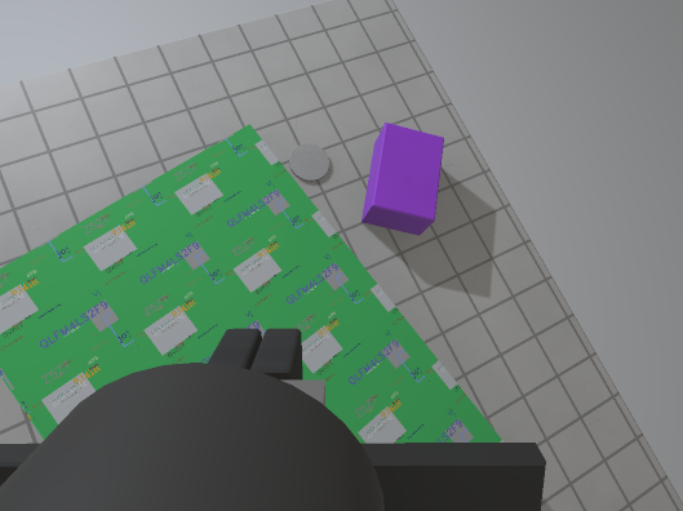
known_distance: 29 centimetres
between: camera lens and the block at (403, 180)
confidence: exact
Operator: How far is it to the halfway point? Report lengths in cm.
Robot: It works out to 14.5 centimetres.
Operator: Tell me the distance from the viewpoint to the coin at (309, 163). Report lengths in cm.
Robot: The coin at (309, 163) has a depth from the camera of 30.9 centimetres.
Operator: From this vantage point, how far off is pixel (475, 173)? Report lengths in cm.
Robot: The distance between the lens and pixel (475, 173) is 33.3 centimetres.
